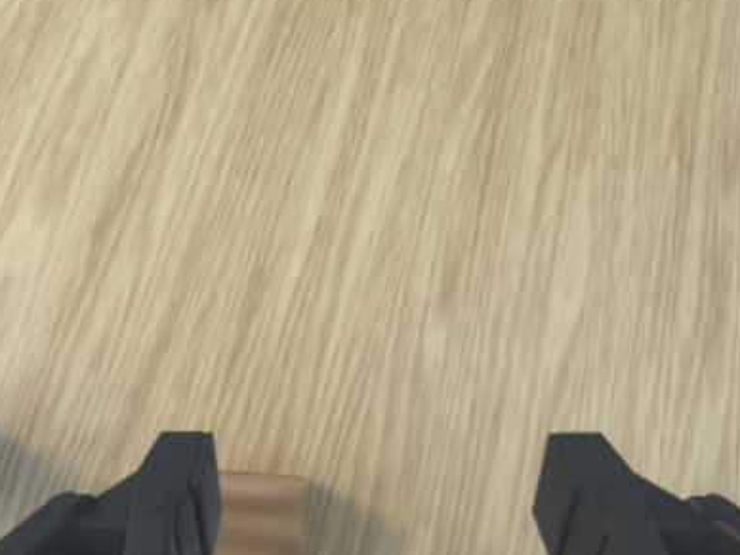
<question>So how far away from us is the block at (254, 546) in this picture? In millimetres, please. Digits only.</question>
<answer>162</answer>
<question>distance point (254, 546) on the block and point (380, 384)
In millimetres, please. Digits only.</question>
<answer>73</answer>
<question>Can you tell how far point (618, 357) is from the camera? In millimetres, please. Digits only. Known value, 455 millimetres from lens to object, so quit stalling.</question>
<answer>455</answer>
